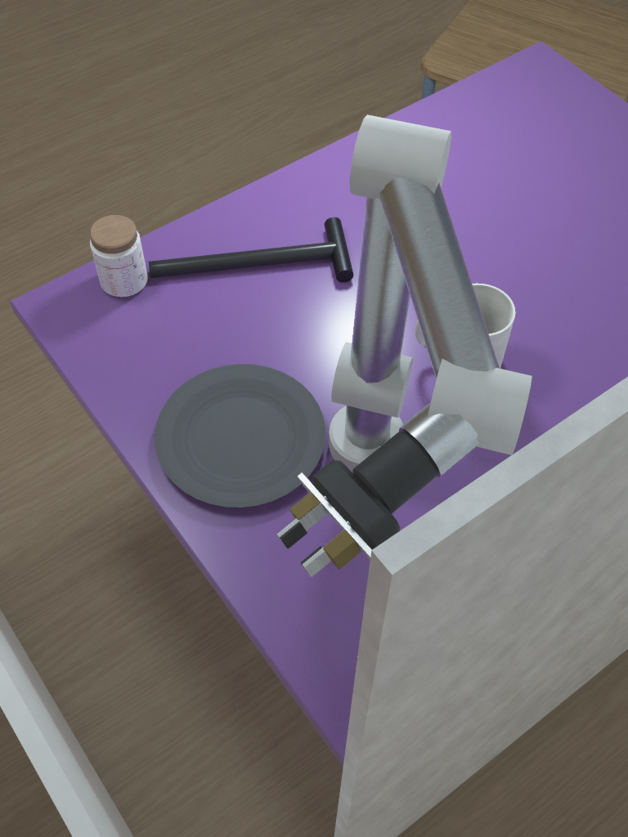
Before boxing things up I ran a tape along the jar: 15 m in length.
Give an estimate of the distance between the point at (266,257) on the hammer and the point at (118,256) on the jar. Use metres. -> 0.22 m
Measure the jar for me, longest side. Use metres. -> Roughly 0.12 m. The 15 m figure must have the wrong number or unit.
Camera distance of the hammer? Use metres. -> 1.43 m
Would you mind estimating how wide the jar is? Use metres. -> 0.07 m
